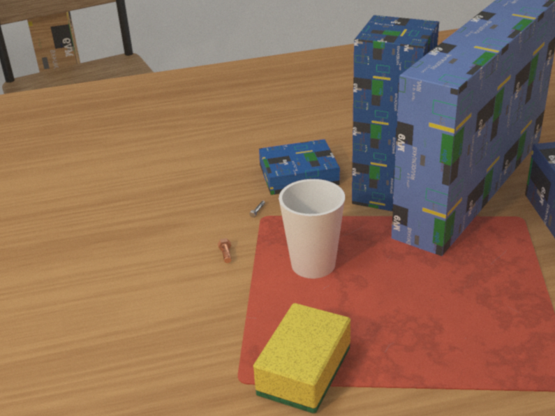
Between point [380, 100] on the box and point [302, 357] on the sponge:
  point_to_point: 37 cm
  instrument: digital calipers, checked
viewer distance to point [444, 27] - 458 cm.
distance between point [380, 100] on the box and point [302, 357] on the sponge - 37 cm.
